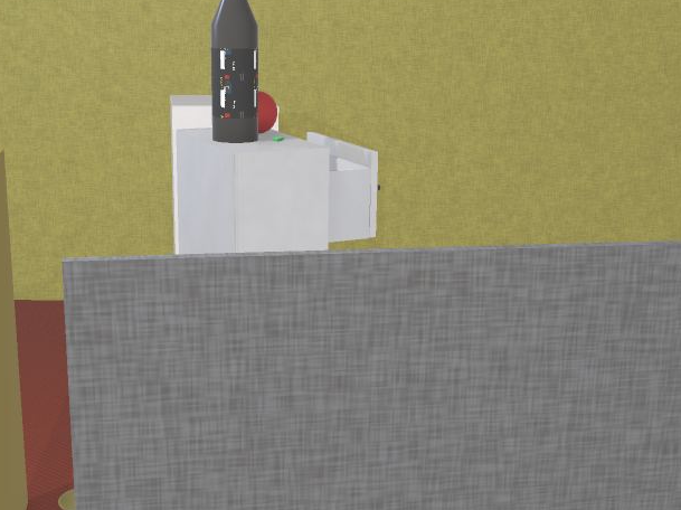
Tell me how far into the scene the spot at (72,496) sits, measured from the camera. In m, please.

approx. 1.76m

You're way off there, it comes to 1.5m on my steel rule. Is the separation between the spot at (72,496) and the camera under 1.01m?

nope

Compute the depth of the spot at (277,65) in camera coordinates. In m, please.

approx. 4.37m

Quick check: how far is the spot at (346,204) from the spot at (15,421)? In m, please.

approx. 1.58m

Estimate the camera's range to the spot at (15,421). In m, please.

approx. 2.61m

